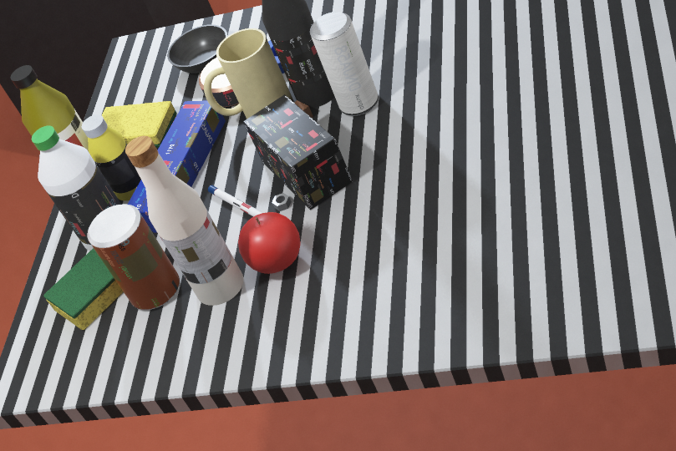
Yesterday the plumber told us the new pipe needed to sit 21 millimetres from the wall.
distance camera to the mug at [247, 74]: 1393 millimetres
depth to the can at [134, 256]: 1223 millimetres
